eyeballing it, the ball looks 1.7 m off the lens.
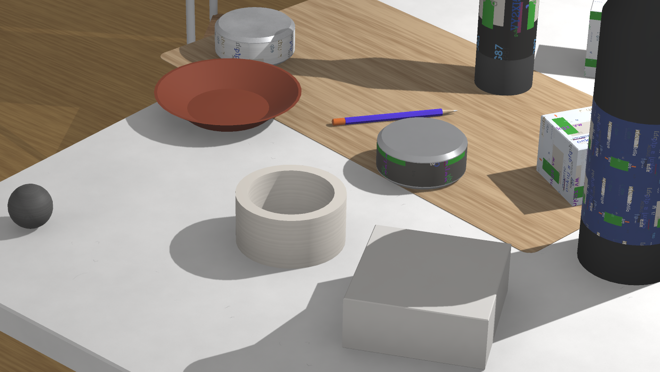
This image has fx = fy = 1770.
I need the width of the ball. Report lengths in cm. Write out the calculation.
Distance ≈ 155.9 cm
Opposite edges: (14, 222), (46, 190)
Apparent size = √((46 − 14)² + (222 − 190)²) = 45 px
True size = distance × apparent size ÷ focal length = 155.9 × 45 ÷ 1770 = 4.0 cm
